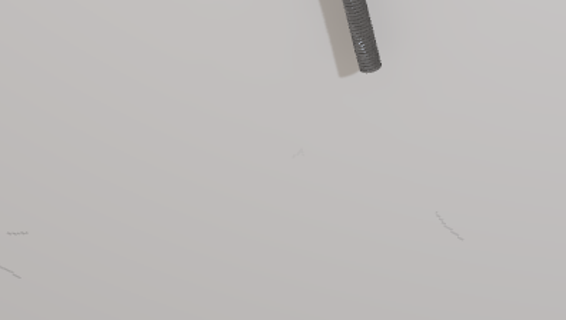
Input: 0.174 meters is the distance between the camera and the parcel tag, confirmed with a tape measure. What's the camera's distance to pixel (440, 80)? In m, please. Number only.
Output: 0.264
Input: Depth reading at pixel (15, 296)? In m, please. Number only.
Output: 0.29
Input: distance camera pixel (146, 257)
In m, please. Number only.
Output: 0.286
